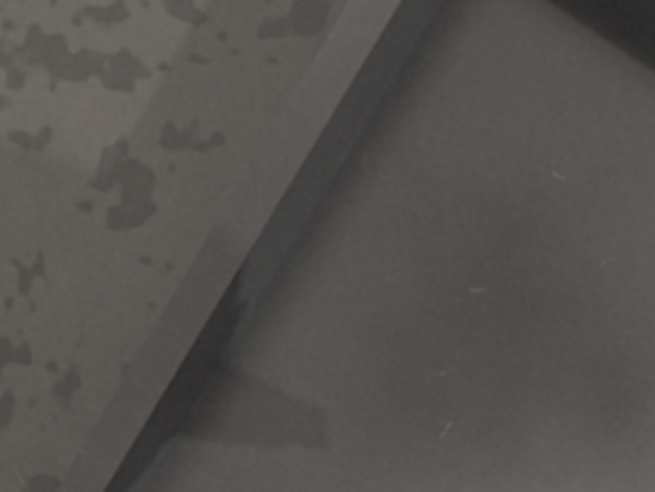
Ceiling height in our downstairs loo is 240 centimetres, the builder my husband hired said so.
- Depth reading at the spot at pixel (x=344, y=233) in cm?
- 15.8 centimetres.
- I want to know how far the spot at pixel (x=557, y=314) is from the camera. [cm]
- 14.6 centimetres.
